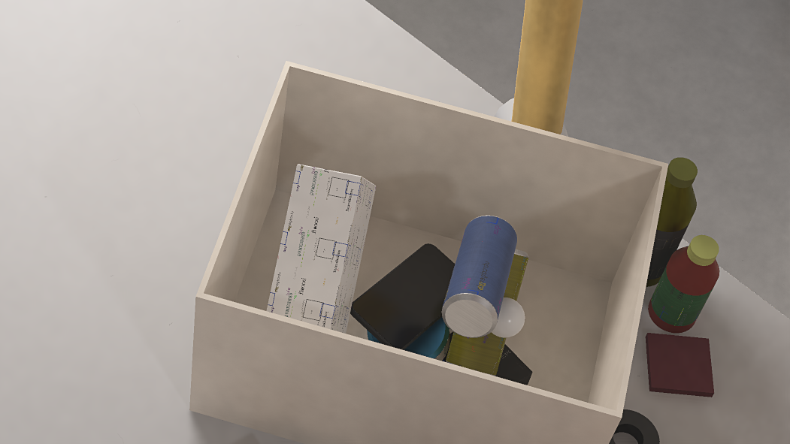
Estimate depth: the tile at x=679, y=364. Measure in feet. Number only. 5.8
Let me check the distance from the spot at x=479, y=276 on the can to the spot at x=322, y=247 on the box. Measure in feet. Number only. 0.5
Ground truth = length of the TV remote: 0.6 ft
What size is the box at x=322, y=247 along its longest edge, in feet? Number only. 0.5
